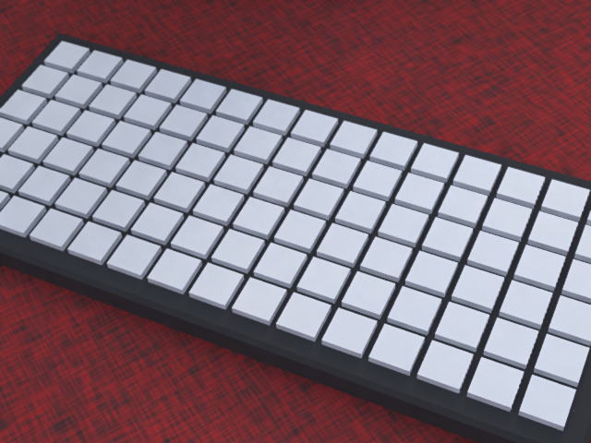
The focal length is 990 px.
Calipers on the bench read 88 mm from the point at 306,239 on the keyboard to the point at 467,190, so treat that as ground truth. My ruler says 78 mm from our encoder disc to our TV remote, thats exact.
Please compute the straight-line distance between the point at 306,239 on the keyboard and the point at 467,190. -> 88 mm.
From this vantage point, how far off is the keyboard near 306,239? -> 495 mm.
